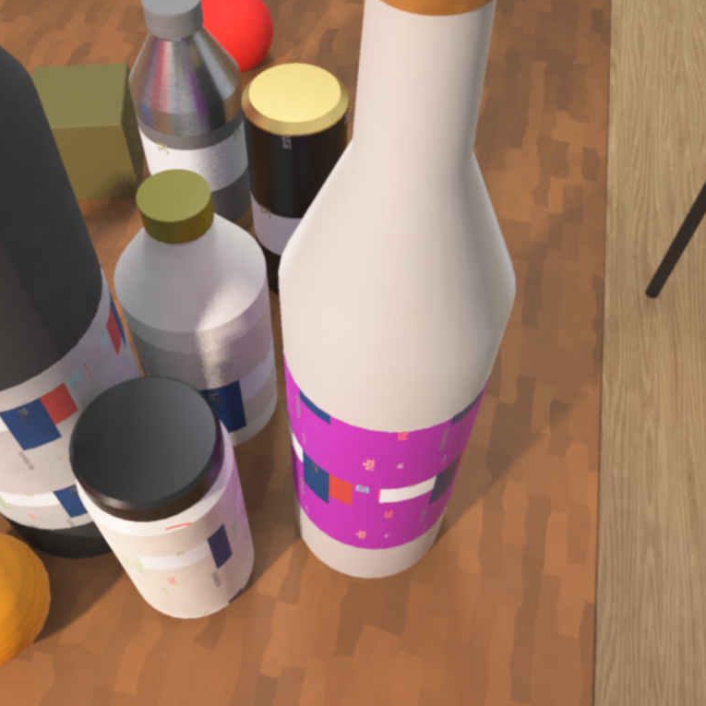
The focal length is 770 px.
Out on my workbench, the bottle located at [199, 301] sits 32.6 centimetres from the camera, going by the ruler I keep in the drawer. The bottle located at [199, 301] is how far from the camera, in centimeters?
32.6 centimetres

